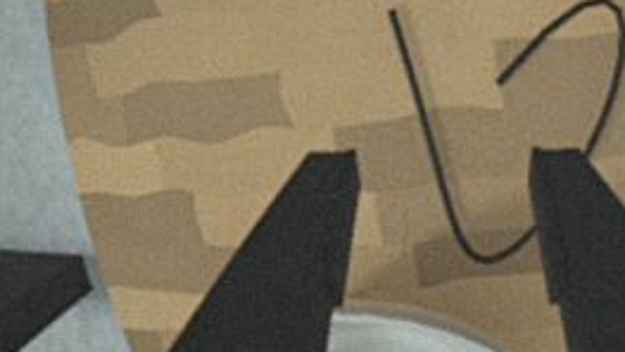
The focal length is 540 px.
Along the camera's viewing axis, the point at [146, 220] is 27.6 cm out.
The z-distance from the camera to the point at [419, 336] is 24.6 cm.
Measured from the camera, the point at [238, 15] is 22.8 cm away.
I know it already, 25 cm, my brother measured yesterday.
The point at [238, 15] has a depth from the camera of 25 cm.
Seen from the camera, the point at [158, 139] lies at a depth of 28.4 cm.
